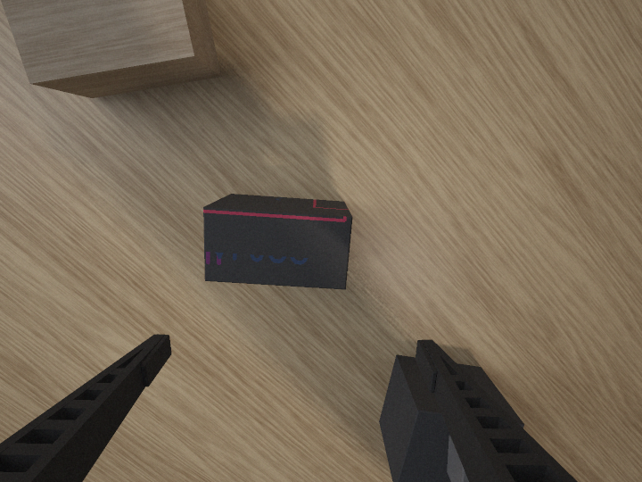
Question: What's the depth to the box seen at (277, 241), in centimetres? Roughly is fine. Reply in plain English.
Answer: The box seen at (277, 241) sits about 18 cm away.

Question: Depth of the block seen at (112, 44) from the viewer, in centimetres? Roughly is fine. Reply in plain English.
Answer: I'd estimate 17 cm.

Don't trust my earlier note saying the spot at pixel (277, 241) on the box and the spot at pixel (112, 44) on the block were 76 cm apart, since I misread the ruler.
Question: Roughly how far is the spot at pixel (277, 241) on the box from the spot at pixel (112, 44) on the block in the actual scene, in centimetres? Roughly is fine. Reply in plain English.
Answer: 13 cm

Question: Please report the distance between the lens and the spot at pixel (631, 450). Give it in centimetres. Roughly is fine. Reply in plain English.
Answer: About 30 cm.

